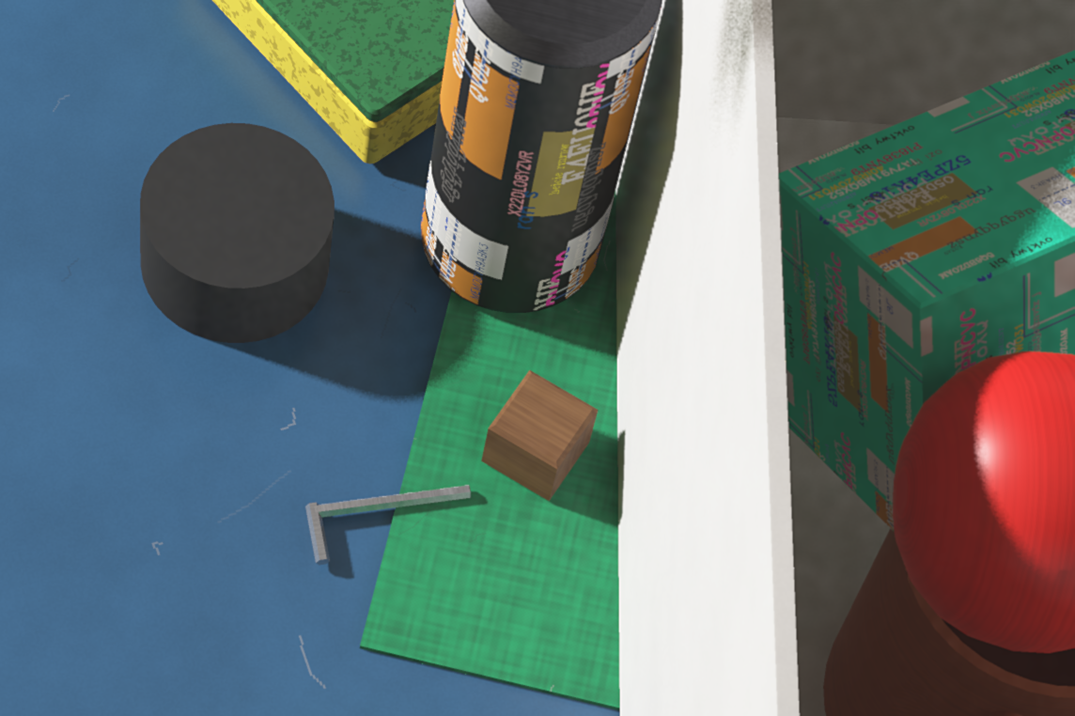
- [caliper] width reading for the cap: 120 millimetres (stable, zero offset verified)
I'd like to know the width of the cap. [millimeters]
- 120 millimetres
